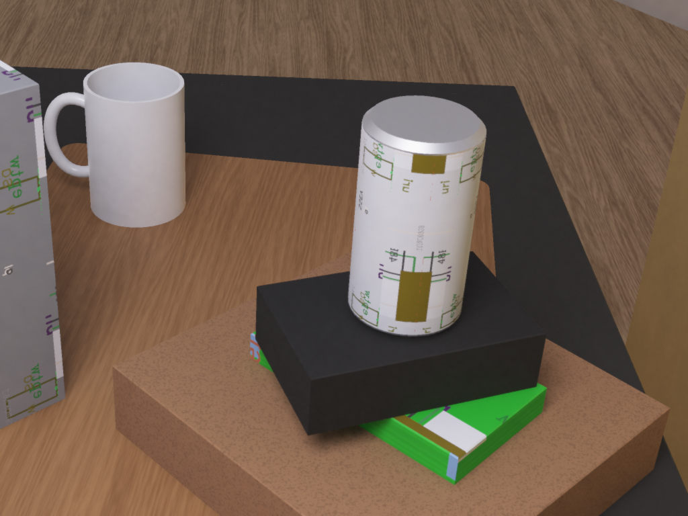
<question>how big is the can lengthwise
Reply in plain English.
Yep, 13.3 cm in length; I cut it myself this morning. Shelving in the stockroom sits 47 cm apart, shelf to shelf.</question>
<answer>The longest visible dimension of the can is 13.3 cm.</answer>
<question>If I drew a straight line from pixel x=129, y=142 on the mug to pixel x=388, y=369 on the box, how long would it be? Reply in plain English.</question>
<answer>A straight line from pixel x=129, y=142 on the mug to pixel x=388, y=369 on the box would be 36.8 cm long.</answer>
